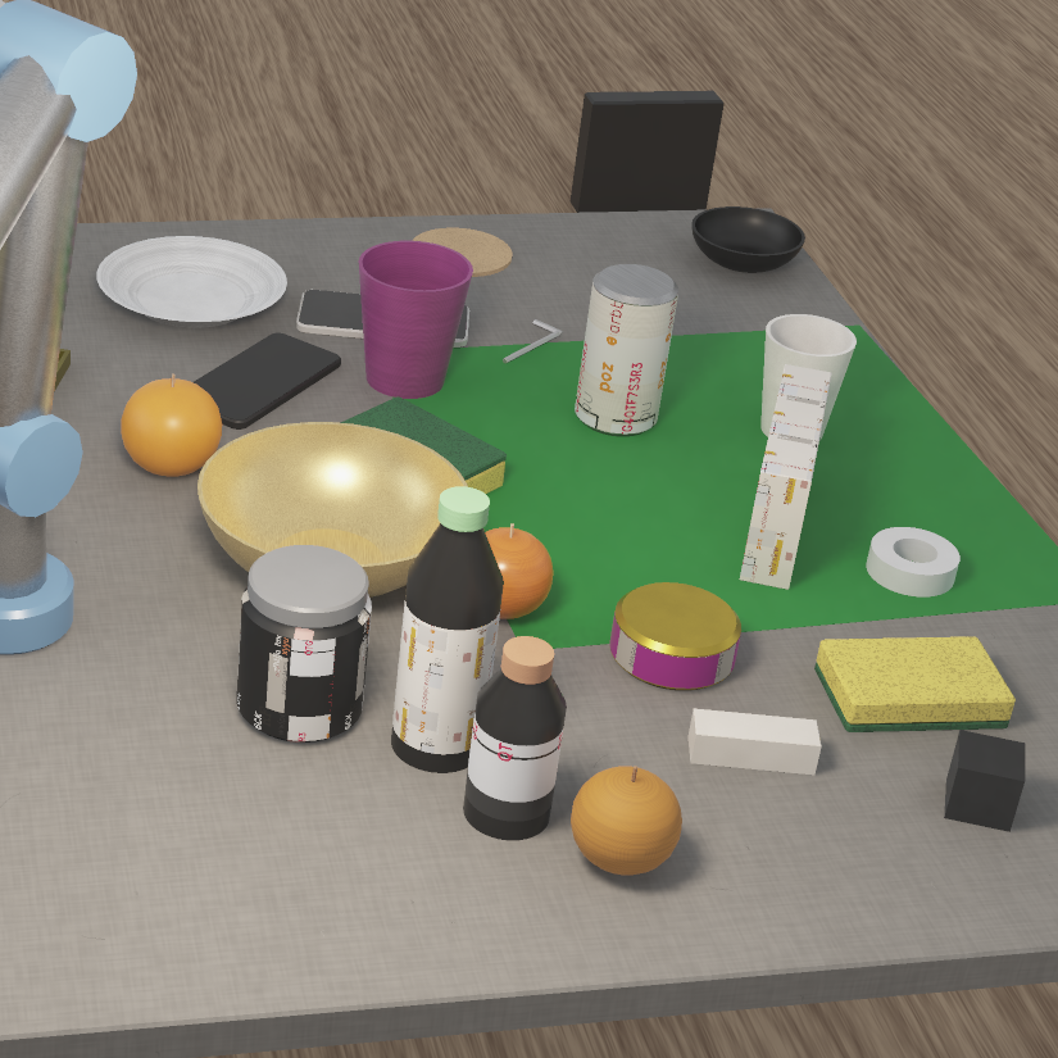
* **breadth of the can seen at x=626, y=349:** 0.06 m
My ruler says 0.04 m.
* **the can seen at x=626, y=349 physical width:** 0.04 m
